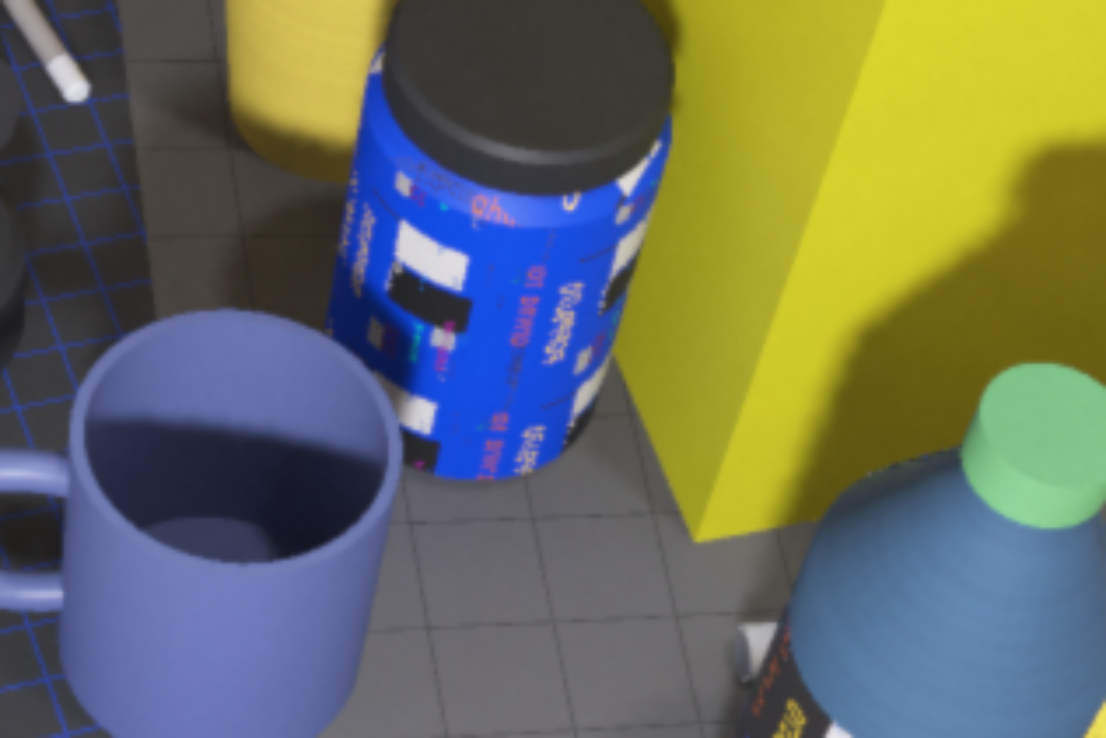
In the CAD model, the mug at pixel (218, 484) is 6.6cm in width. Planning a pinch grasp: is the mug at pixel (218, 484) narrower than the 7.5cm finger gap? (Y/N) Y
